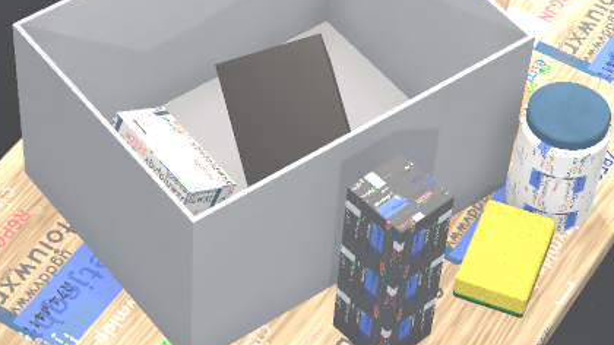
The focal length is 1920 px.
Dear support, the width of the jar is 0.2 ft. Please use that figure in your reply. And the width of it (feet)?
0.2 ft
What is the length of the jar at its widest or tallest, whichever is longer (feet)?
~0.3 ft
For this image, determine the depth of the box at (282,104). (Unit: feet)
~4.6 ft
